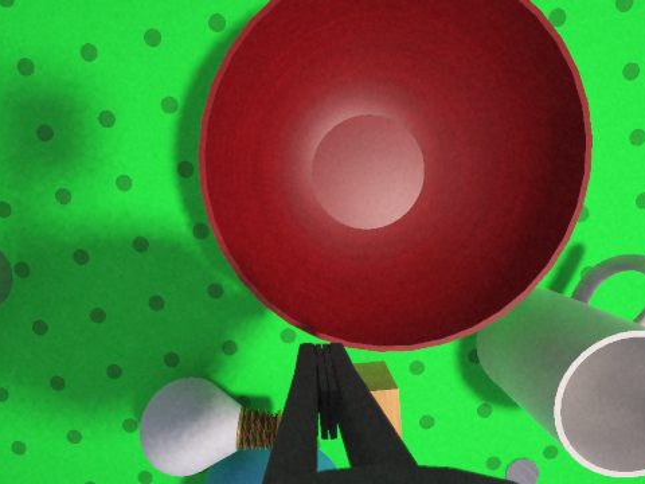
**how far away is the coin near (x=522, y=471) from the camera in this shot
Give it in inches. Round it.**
~11 inches.

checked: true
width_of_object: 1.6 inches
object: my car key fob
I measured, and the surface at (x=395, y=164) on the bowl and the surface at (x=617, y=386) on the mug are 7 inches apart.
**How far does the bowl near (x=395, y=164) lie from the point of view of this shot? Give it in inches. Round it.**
~9 inches.

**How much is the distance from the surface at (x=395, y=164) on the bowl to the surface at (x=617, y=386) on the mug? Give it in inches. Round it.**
7 inches.

